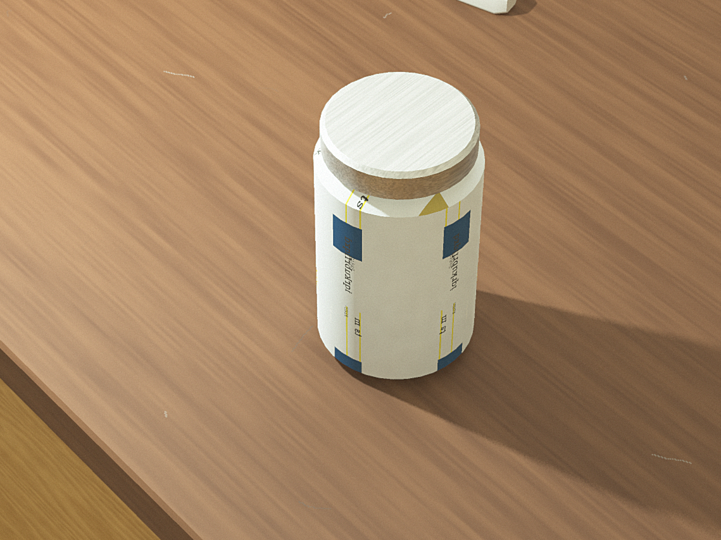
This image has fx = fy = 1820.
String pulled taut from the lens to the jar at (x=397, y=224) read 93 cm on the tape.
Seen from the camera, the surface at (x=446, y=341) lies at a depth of 100.8 cm.
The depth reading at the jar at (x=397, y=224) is 93 cm.
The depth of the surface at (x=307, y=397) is 101.9 cm.
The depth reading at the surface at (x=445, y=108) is 94.6 cm.
